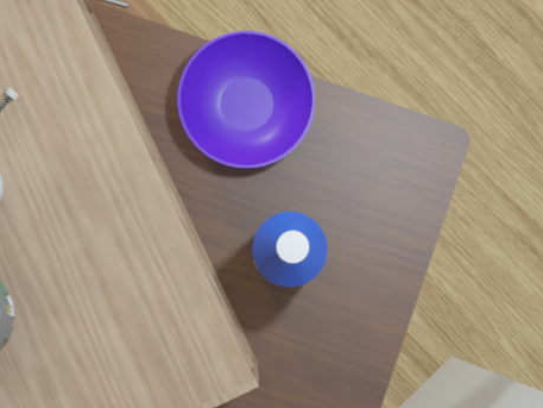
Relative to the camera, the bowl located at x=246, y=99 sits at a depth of 1.79 m.
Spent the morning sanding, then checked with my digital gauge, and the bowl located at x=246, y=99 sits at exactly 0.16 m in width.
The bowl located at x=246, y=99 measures 0.16 m across.
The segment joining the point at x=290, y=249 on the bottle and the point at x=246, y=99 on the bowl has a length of 0.37 m.
